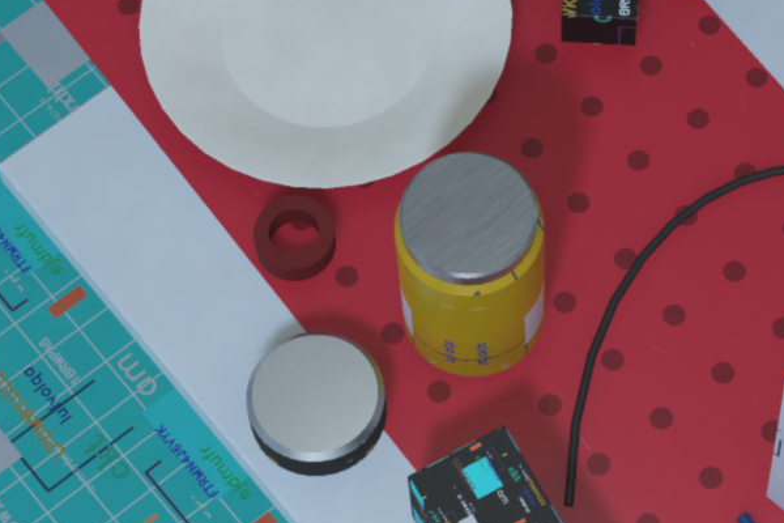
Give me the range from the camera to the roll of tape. 6.7 ft
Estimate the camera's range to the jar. 6.2 ft
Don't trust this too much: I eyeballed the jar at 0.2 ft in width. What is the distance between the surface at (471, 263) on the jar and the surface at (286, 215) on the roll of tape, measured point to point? 0.7 ft
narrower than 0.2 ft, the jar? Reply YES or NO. NO
